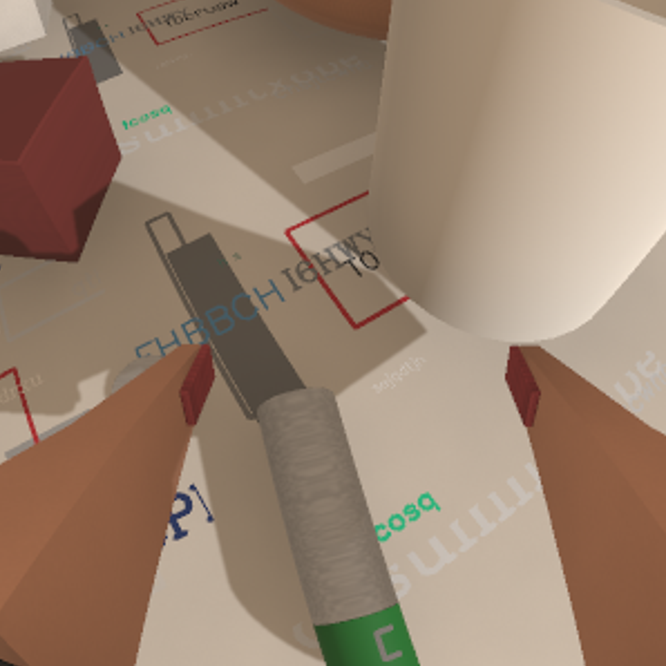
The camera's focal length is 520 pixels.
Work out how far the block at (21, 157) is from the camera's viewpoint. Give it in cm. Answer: 10.6 cm
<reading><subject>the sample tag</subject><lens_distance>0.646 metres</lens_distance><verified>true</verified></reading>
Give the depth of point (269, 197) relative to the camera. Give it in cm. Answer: 15.7 cm
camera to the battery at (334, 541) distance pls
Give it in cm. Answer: 9.7 cm
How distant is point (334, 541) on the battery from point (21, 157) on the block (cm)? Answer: 11.2 cm
